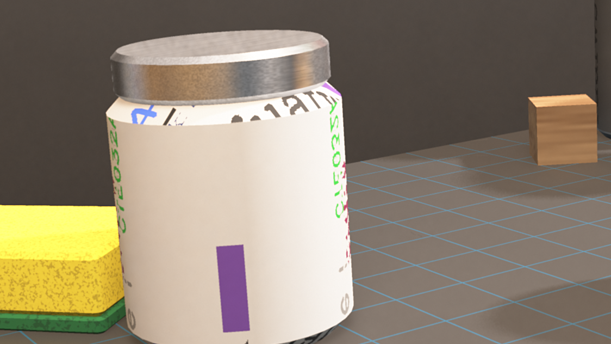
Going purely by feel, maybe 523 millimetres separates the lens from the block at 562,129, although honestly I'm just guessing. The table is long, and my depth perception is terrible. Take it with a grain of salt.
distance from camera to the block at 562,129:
649 millimetres
